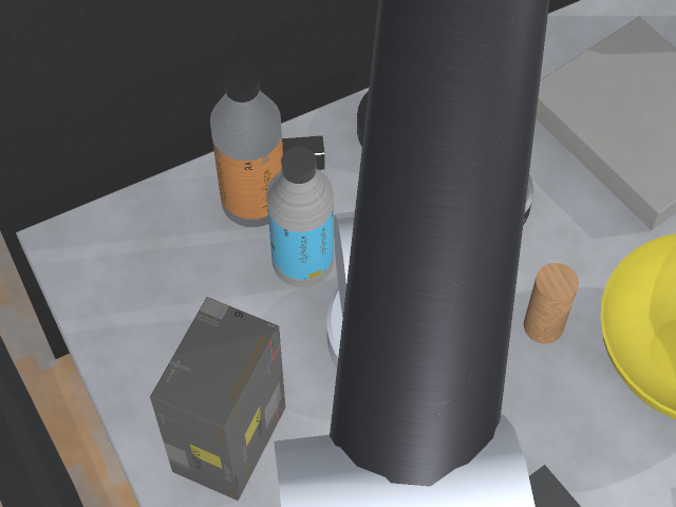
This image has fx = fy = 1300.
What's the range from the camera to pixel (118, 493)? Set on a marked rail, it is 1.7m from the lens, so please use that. 1.7m.
